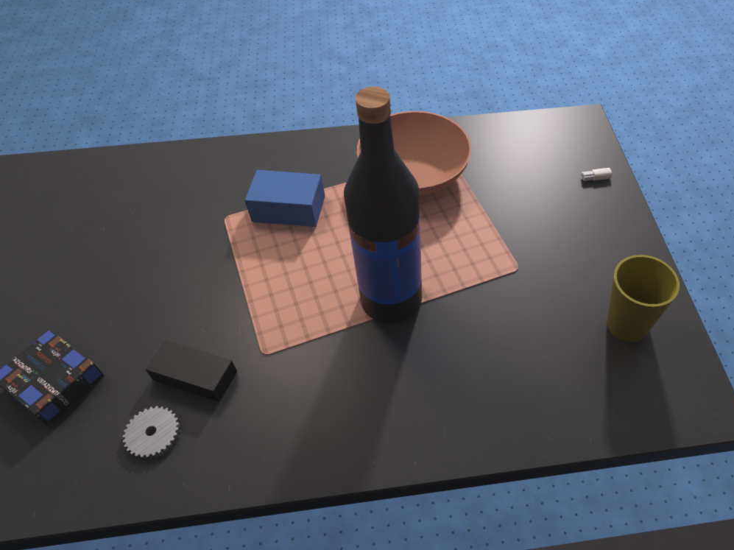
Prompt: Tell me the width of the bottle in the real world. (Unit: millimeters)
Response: 73 mm

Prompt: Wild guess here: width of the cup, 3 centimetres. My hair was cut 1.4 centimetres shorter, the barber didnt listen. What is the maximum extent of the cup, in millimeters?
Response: 100 mm

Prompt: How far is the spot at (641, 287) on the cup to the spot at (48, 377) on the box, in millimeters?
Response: 668 mm

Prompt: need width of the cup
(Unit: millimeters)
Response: 71 mm

